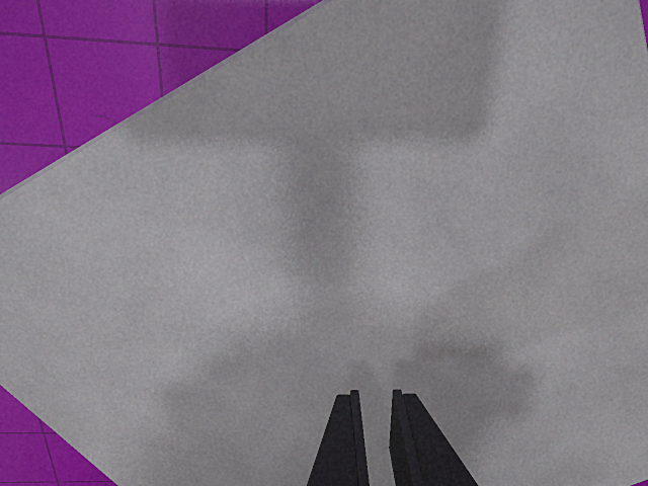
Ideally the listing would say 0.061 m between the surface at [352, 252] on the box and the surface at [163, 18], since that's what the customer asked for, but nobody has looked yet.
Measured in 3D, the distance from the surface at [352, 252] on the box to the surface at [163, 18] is 0.073 m.
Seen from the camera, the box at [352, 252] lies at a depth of 0.092 m.
